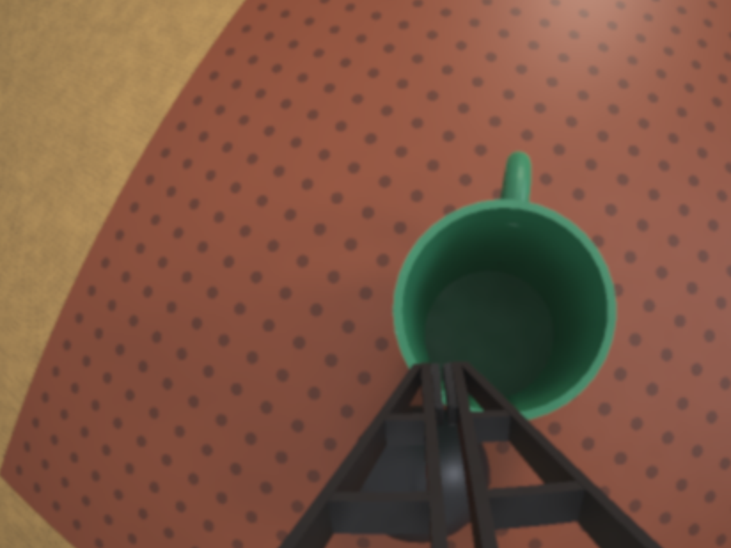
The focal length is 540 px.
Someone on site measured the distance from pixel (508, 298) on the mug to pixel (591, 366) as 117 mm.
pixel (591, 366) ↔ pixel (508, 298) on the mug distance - 117 mm
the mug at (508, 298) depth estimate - 277 mm
